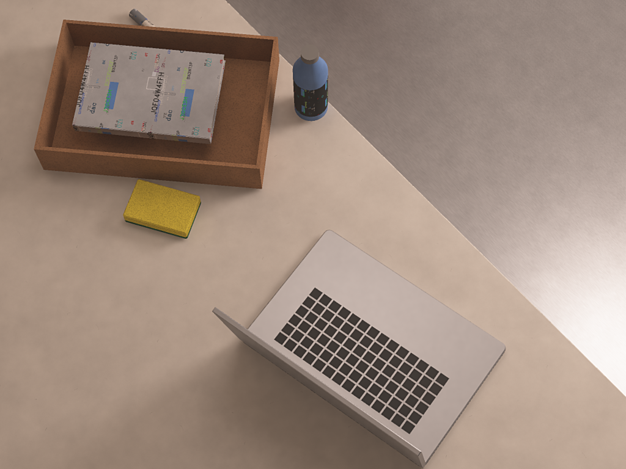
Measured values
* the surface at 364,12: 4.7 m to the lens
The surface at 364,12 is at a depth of 4.7 m.
